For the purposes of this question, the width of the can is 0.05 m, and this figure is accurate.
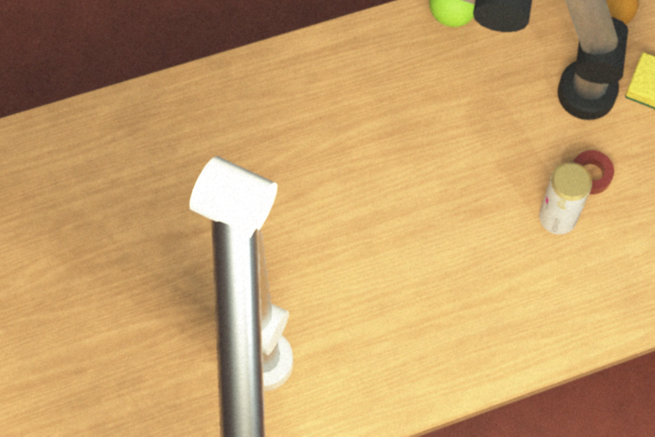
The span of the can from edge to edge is 0.05 m.
